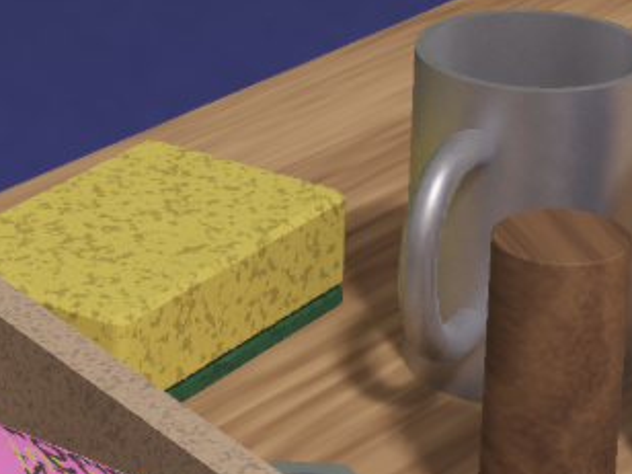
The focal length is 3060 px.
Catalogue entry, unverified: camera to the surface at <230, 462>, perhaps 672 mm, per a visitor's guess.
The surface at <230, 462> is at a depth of 632 mm.
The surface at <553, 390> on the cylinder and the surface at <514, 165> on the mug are 95 mm apart.
